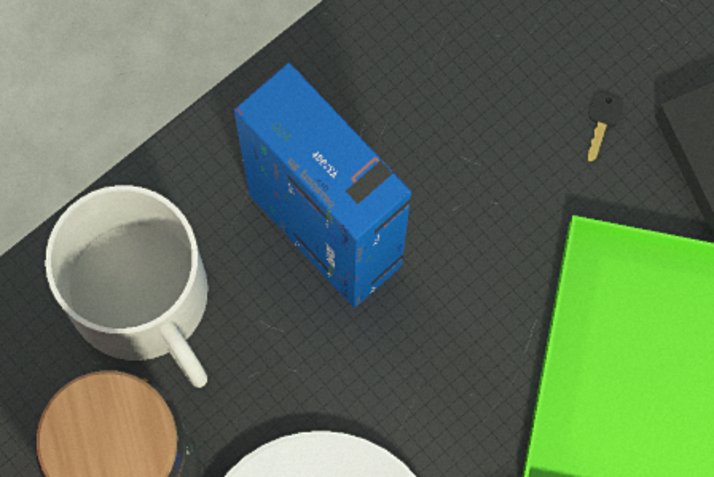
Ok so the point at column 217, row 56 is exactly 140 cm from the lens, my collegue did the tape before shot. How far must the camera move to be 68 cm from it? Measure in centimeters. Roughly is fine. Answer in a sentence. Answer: That comes to 72 cm.
